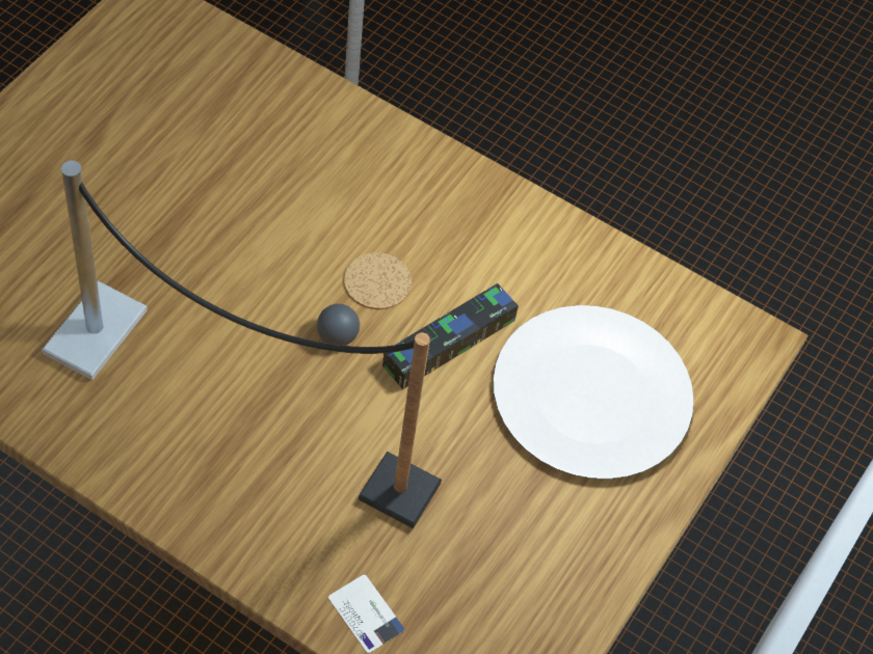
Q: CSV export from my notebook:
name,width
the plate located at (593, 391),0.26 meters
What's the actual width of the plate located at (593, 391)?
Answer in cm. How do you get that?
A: Actual size: about 26.0 cm (given)
There's nothing to calculate: the width is 26.0 cm.
